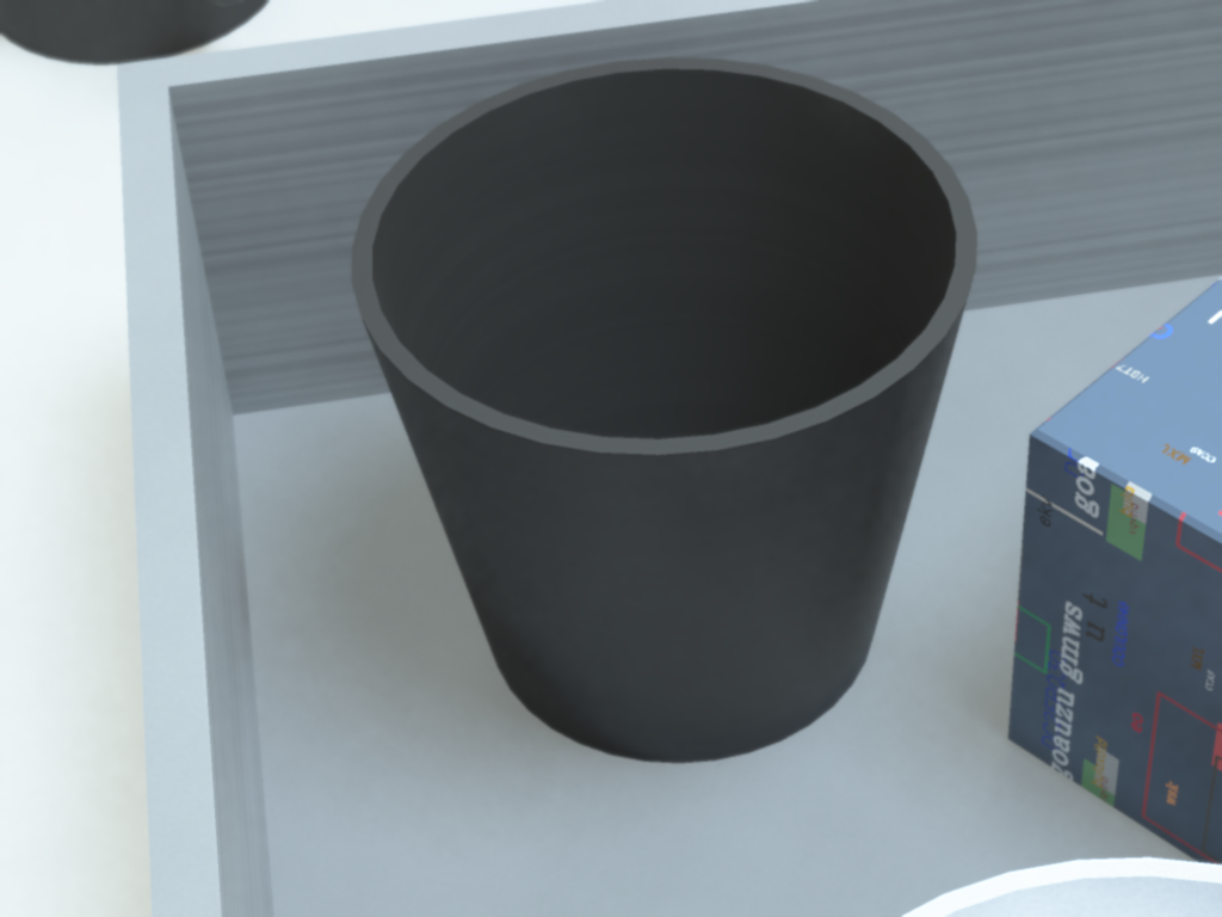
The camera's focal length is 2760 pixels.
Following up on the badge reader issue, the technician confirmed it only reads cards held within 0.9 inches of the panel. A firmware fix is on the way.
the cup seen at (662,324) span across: 3.3 inches
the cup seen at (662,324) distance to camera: 17.9 inches
